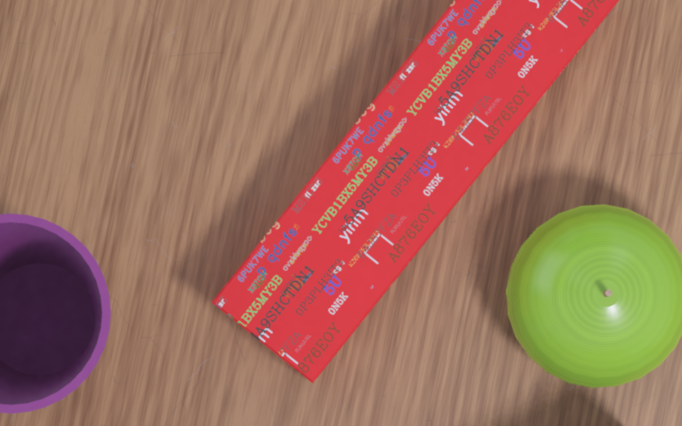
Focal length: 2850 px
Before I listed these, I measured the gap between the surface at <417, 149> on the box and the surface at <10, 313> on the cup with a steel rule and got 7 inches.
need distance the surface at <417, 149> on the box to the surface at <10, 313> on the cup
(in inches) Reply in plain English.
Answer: It comes to 7 inches.
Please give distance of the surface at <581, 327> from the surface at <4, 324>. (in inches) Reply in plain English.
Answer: Straight line: 9.2 inches.
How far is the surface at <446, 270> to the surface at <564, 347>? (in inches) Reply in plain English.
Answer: Straight line: 3.1 inches.
